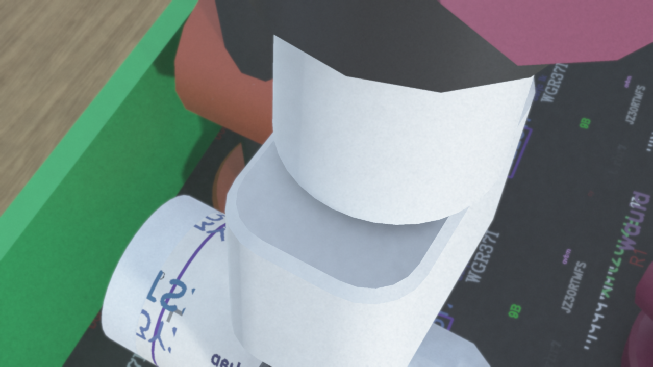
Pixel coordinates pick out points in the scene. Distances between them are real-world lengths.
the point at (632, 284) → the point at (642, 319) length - 2.5in
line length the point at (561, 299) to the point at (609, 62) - 10.2in
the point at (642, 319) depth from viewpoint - 27in
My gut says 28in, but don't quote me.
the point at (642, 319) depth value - 27in
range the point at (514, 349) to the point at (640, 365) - 3.5in
